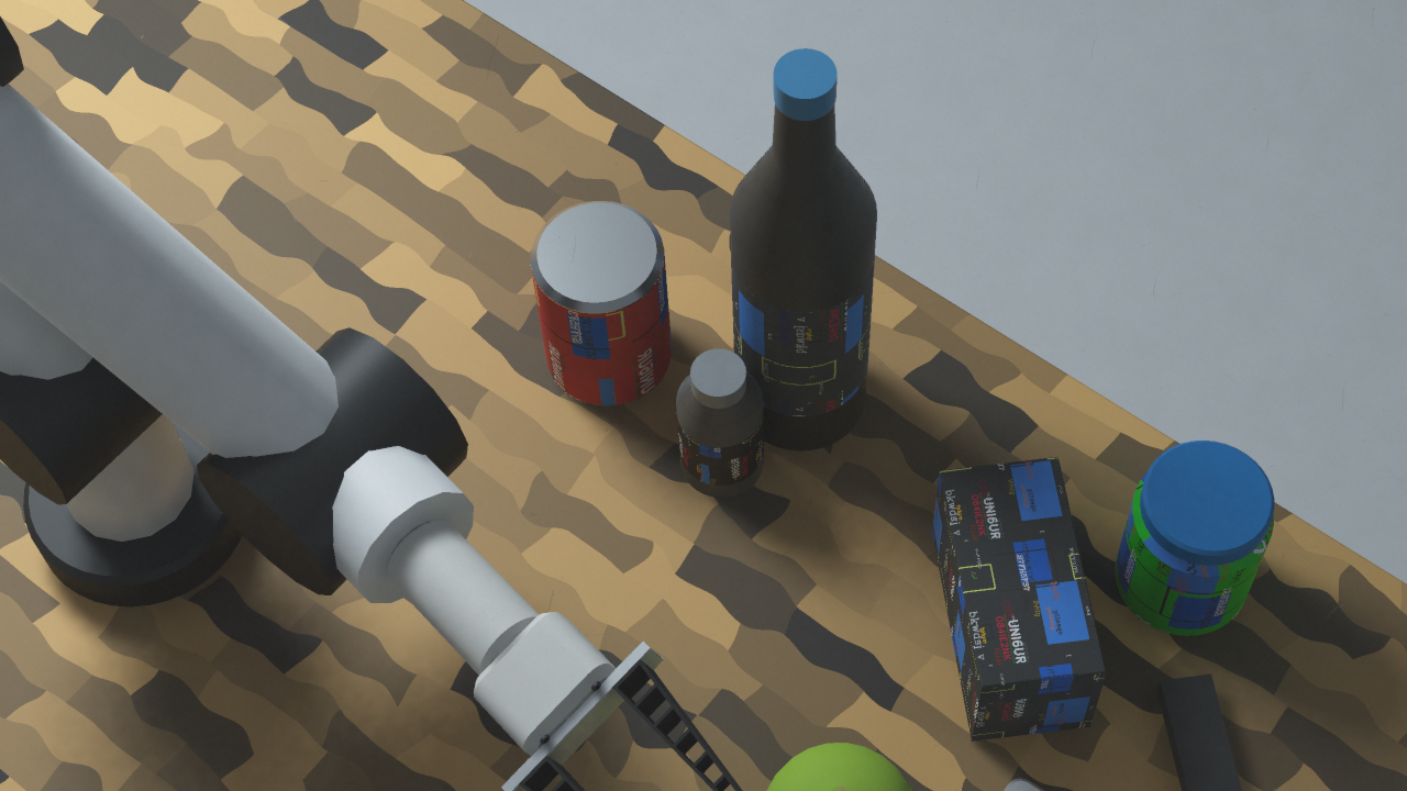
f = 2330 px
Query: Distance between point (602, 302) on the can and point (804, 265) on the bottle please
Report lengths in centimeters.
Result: 13.8 centimetres
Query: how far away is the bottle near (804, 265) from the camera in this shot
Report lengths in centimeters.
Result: 117.5 centimetres
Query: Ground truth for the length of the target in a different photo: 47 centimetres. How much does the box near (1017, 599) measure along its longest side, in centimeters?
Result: 14.4 centimetres
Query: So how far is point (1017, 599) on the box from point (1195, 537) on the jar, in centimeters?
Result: 9.6 centimetres
